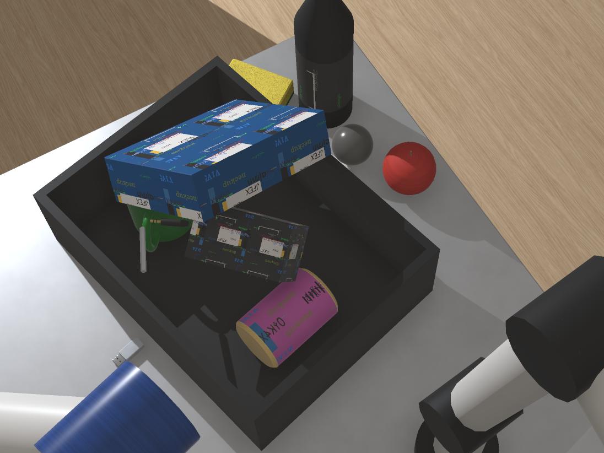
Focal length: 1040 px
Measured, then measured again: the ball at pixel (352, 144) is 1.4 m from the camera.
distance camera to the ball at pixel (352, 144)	1.4 m
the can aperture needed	0.07 m
